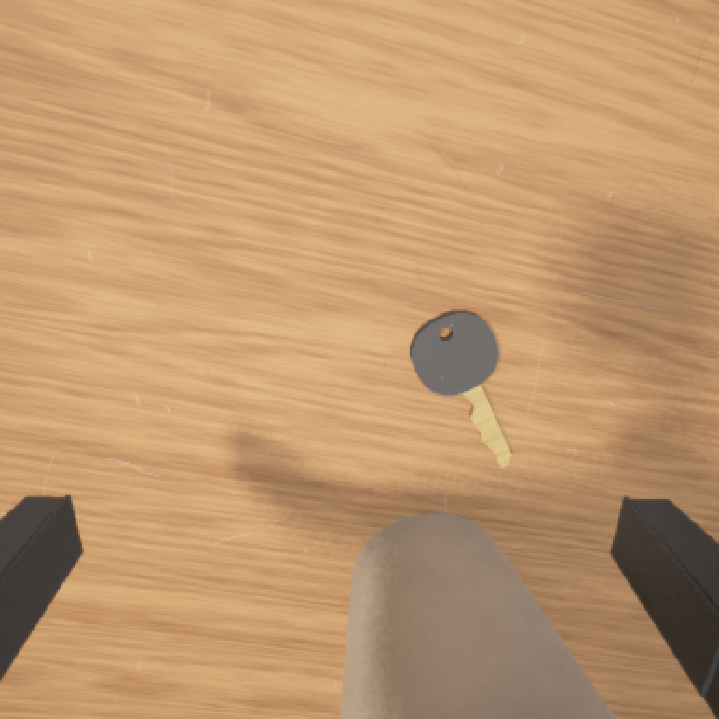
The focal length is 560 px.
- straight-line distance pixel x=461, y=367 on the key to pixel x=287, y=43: 96 millimeters.
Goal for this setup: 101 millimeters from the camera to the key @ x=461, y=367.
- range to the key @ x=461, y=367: 165 millimeters.
